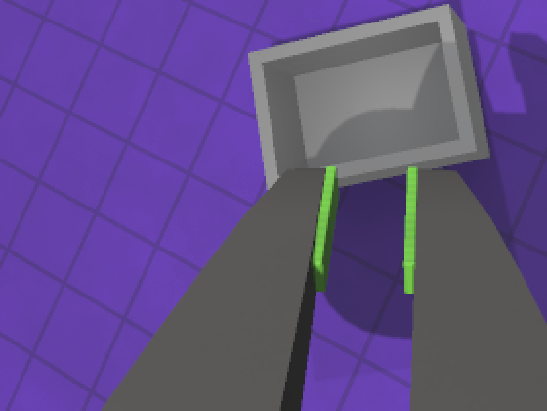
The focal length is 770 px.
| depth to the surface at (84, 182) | 42 centimetres |
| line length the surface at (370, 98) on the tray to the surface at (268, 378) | 26 centimetres |
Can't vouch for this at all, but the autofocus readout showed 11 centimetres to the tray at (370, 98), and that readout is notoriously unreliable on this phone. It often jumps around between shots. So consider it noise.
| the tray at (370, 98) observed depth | 35 centimetres |
